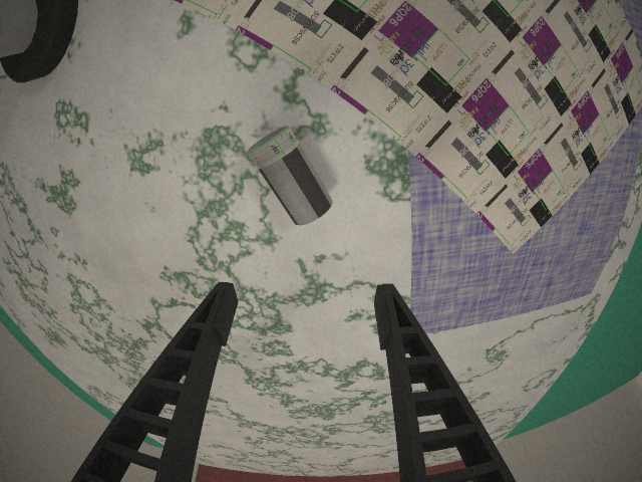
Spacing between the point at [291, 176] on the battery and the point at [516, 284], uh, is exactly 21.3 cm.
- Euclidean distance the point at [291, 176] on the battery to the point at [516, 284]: 21.3 cm
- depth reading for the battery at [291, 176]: 14.2 cm
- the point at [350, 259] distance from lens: 20.3 cm
